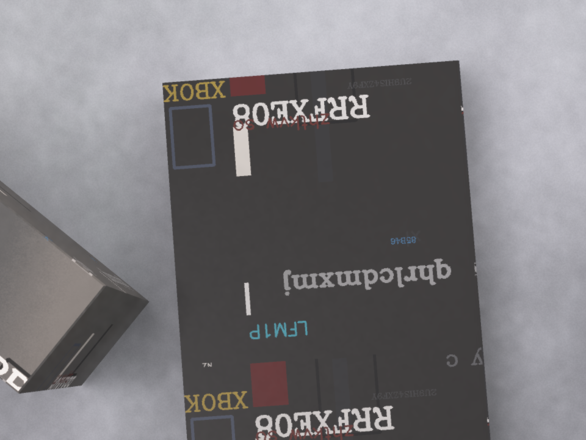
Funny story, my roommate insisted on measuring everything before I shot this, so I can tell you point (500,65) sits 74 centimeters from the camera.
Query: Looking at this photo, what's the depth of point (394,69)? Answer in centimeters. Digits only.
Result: 71.4
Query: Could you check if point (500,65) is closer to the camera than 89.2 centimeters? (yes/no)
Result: Yes
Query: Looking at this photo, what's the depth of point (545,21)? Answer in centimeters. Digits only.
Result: 74.1
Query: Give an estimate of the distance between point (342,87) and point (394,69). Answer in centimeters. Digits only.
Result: 2.2
